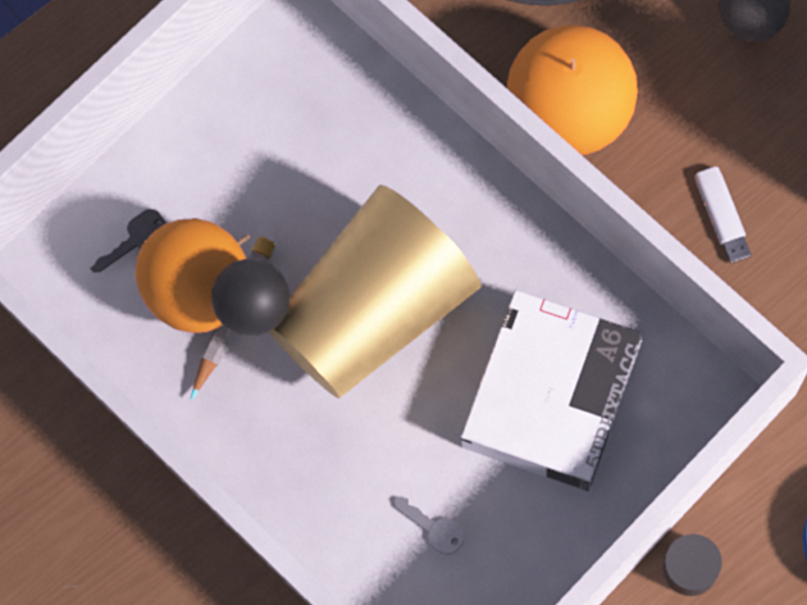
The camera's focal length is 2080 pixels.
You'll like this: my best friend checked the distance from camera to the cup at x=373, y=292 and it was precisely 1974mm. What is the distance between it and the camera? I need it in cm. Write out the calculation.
Depth = 197.4 cm (as stated)
There's nothing to calculate: the depth is 197.4 cm.
